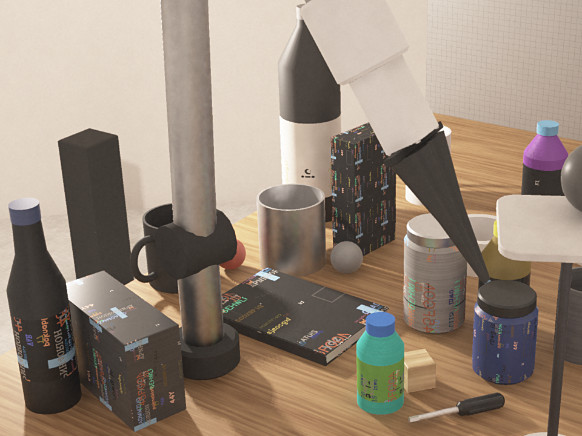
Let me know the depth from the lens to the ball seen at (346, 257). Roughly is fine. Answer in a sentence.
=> That's 136 cm.
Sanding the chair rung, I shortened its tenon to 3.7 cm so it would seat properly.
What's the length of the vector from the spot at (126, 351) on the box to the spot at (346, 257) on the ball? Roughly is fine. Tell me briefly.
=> About 40 cm.
